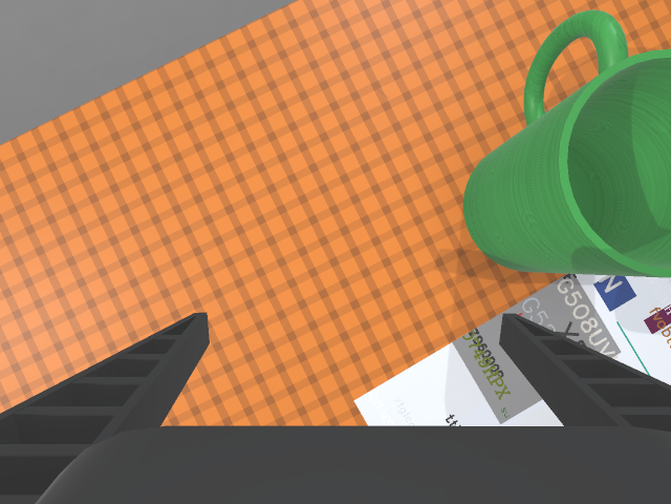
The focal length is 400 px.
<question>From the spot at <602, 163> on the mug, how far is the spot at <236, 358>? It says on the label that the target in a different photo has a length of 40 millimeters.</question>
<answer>~236 millimeters</answer>
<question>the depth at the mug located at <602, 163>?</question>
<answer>~222 millimeters</answer>
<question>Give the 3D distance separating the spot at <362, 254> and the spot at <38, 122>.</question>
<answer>~848 millimeters</answer>
